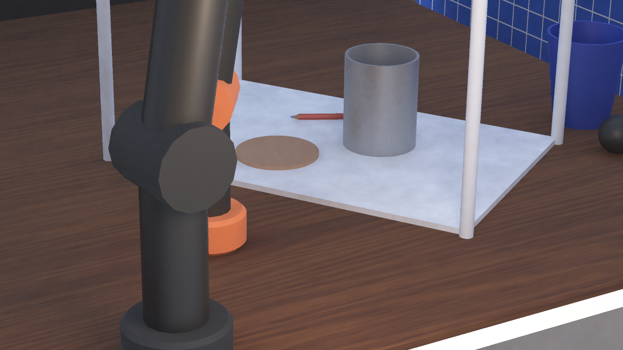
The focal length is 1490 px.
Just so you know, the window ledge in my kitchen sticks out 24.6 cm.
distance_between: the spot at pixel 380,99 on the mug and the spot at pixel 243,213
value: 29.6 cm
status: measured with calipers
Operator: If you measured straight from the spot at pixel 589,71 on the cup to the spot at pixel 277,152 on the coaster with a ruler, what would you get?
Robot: Straight line: 42.7 cm.
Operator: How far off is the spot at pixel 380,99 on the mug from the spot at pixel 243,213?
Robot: I get 29.6 cm.
